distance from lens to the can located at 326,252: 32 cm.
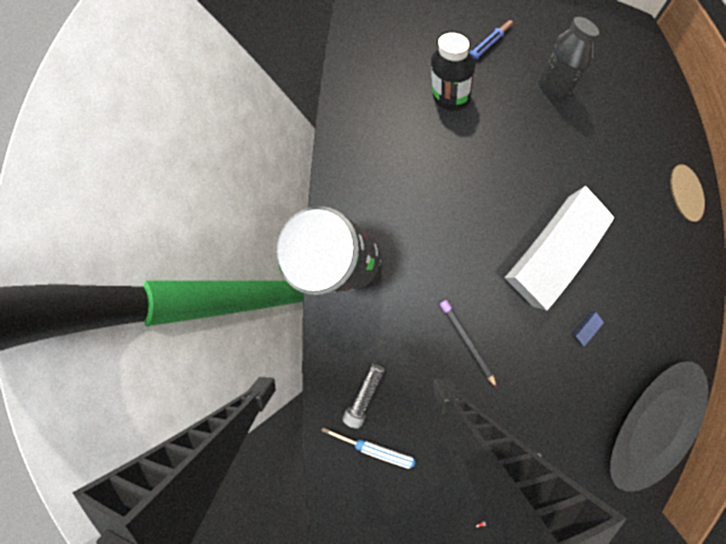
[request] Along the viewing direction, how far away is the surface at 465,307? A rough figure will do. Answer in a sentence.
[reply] The depth is 43 cm.
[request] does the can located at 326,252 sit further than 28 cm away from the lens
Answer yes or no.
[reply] yes
